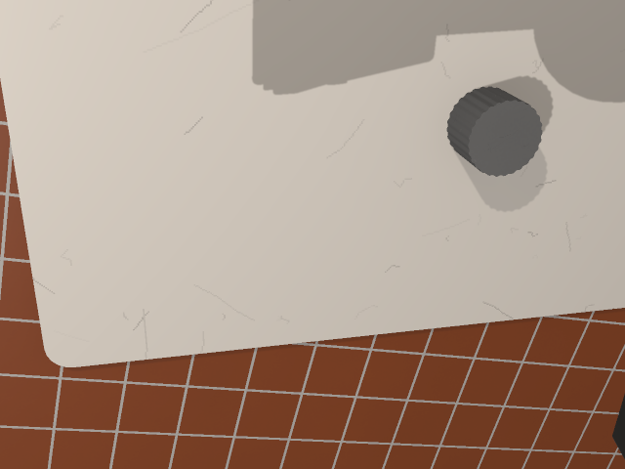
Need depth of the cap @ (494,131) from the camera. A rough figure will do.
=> It's 22 centimeters away.
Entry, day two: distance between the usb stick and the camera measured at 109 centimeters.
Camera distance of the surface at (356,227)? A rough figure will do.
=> Estimated at 24 centimeters.
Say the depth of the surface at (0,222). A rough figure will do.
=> The depth is 22 centimeters.
